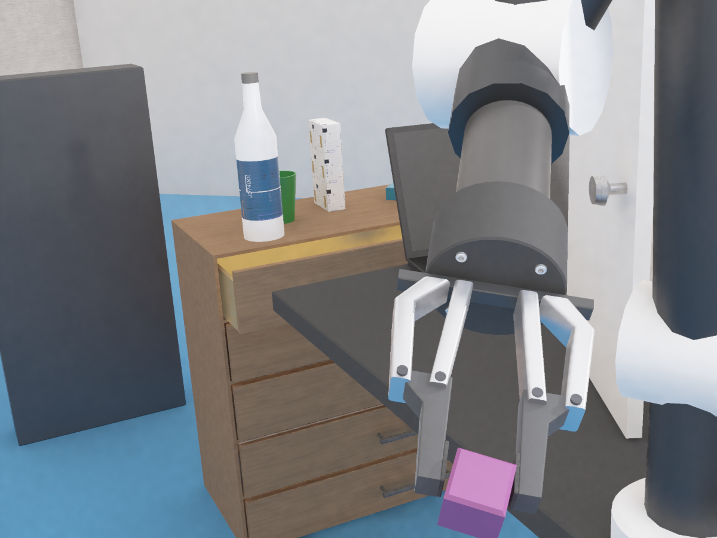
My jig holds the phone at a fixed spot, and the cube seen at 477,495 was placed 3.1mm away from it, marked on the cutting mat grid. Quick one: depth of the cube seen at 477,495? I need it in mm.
I think there's been a mix-up: it looks like 315mm, not 3.1mm.

